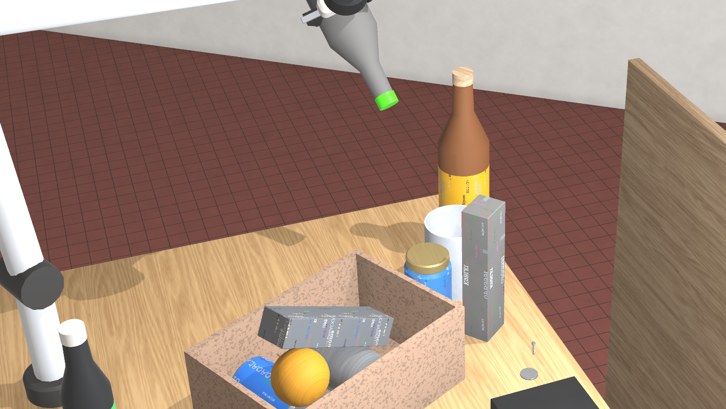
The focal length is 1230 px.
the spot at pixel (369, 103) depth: 13 feet.
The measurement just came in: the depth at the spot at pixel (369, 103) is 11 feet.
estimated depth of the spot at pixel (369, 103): 11 feet.
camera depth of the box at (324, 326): 4 feet.
